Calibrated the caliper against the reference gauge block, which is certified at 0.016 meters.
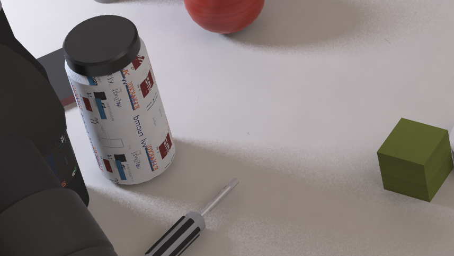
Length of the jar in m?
0.15

